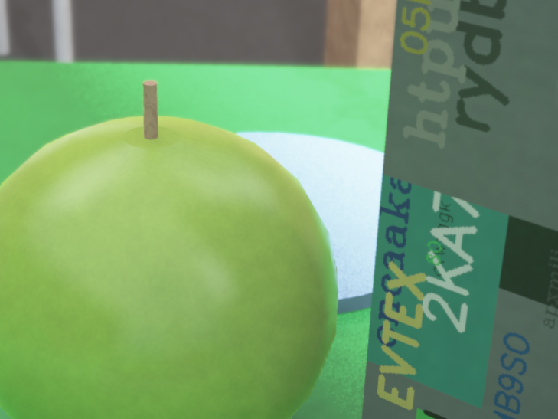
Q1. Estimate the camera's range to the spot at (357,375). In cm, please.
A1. 26.4

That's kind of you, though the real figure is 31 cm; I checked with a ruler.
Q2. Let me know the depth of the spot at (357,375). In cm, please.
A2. 31

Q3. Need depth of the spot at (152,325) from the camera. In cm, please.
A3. 22.7

